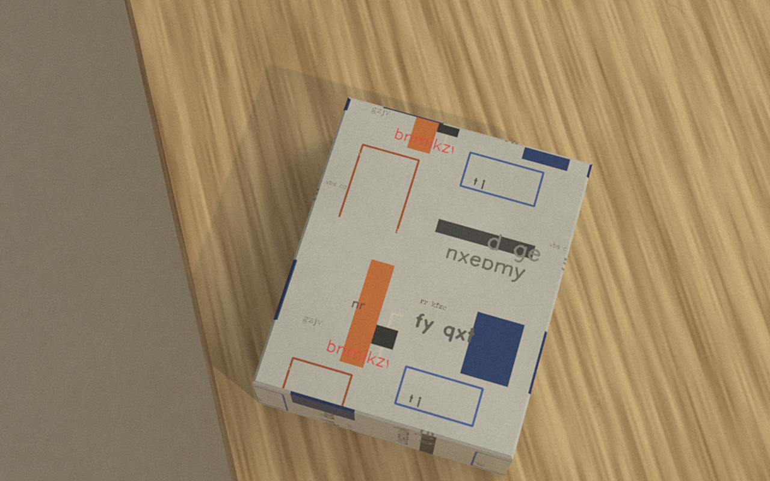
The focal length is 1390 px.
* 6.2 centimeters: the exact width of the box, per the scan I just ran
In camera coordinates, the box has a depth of 32.9 centimeters.
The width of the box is 6.2 centimeters.
